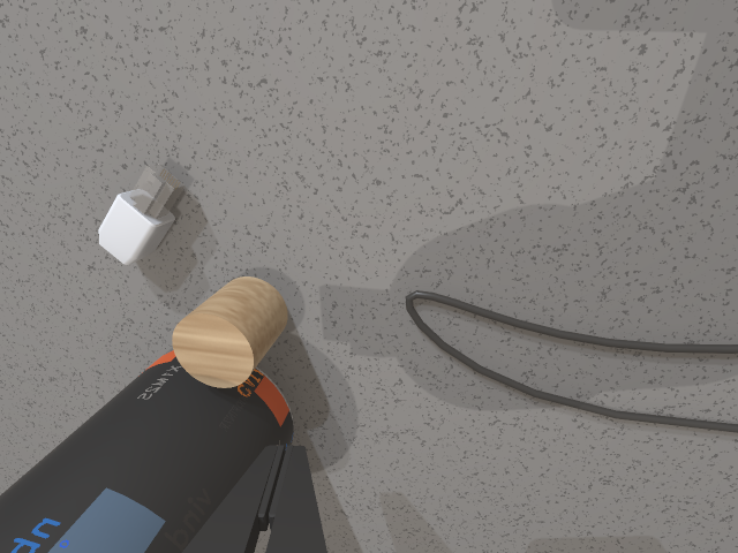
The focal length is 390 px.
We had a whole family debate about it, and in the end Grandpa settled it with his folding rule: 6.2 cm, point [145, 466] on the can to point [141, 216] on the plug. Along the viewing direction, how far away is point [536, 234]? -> The camera is 9.8 cm from point [536, 234].
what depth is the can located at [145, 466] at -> The depth is 8.7 cm.
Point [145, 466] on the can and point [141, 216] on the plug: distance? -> Using the given value, 6.2 cm.
